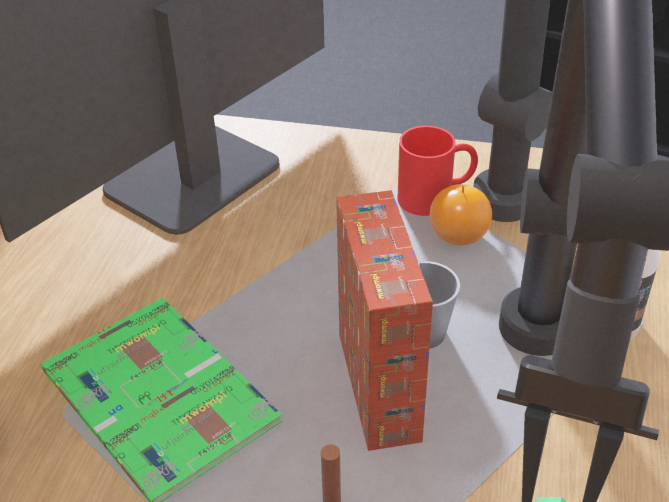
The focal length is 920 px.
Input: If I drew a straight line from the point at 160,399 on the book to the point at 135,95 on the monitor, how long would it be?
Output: 39.9 centimeters
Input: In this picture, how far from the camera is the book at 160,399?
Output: 101.9 centimeters
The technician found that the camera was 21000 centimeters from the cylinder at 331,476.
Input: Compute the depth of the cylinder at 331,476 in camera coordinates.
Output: Roughly 88.6 centimeters. The 21000 centimeters figure must have the wrong number or unit.
